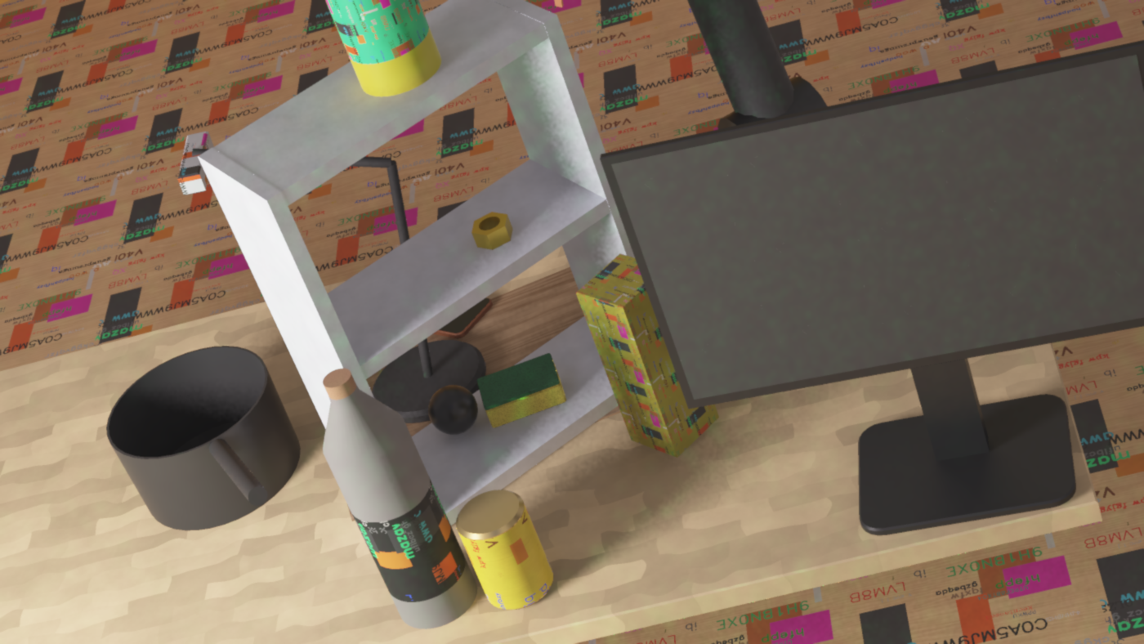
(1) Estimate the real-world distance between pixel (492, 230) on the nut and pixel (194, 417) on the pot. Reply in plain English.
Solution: 0.54 m
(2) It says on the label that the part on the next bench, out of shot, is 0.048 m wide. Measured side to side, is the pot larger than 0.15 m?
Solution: yes
